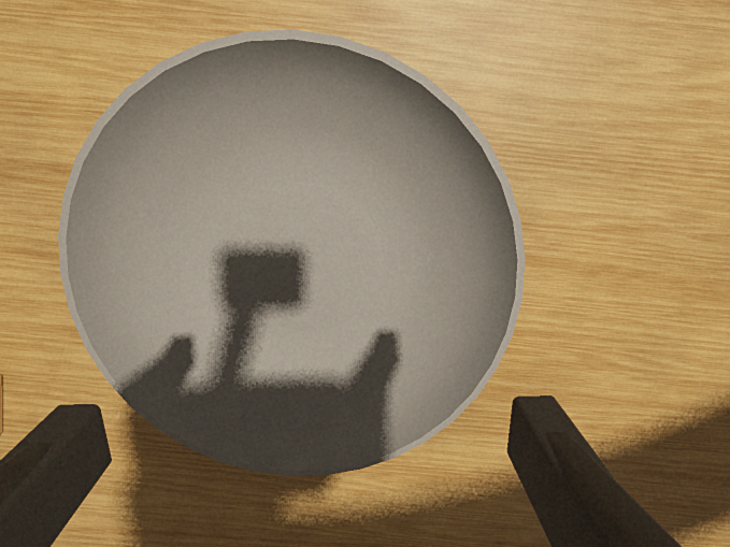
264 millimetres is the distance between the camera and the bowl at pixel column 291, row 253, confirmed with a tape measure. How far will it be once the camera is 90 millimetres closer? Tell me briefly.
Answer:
It works out to 174 millimetres.
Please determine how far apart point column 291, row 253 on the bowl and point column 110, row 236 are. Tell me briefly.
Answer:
It comes to 95 millimetres.
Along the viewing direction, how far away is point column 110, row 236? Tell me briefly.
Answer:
Depth: 231 millimetres.
